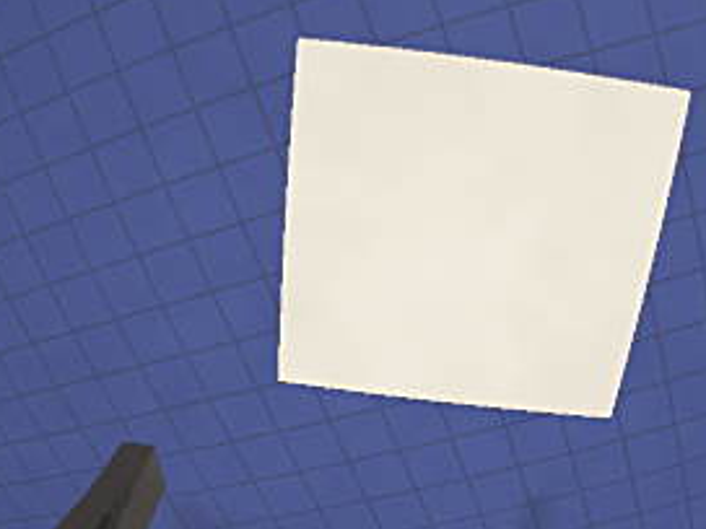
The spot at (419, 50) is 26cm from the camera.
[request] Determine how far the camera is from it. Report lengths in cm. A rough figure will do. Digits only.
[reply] 26
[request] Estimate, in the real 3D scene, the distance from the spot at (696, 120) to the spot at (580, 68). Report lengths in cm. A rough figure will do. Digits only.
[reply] 5
